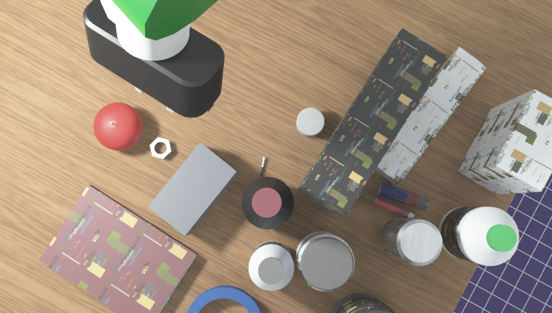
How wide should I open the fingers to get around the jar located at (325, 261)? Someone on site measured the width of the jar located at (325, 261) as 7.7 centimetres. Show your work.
Physical size ≈ 7.7 cm (from the question)
No estimate is needed, so the answer is 7.7 cm.
